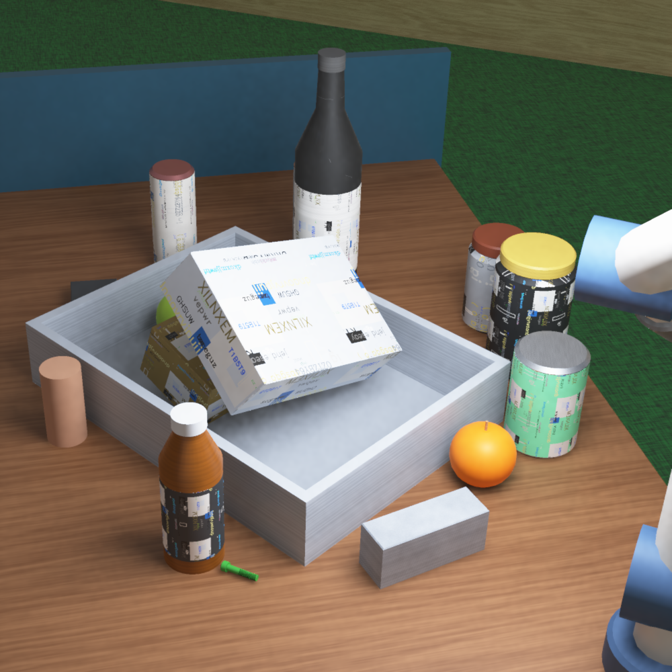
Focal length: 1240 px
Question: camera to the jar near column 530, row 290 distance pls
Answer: The scene depth at the jar near column 530, row 290 is 1.279 m.

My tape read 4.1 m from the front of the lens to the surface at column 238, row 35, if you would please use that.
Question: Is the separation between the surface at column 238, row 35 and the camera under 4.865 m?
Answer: Yep

